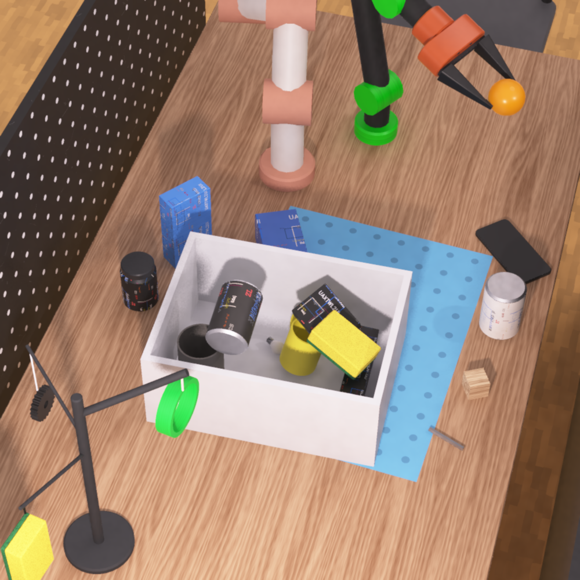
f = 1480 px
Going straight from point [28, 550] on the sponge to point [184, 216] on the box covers 0.9m.
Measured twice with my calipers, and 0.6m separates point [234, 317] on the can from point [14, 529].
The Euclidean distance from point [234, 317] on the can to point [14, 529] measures 0.6m.
